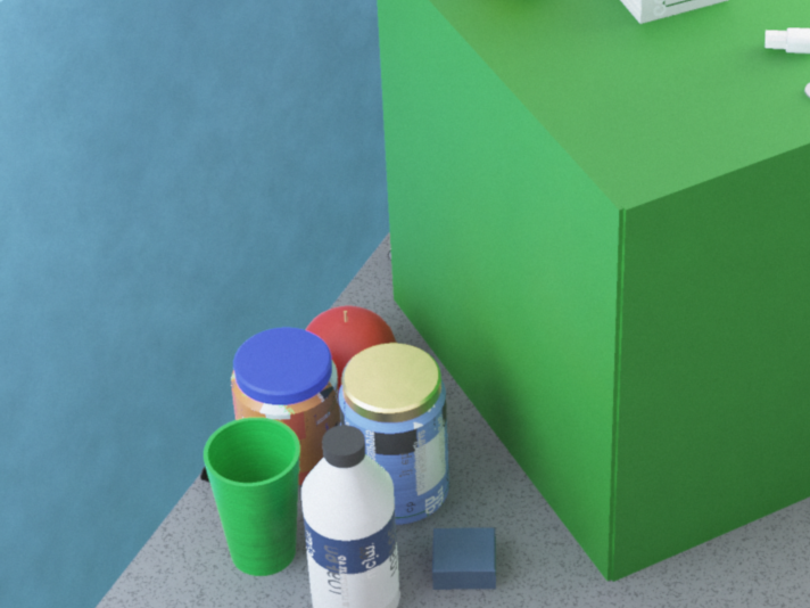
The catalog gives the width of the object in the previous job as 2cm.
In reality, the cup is 6cm wide.
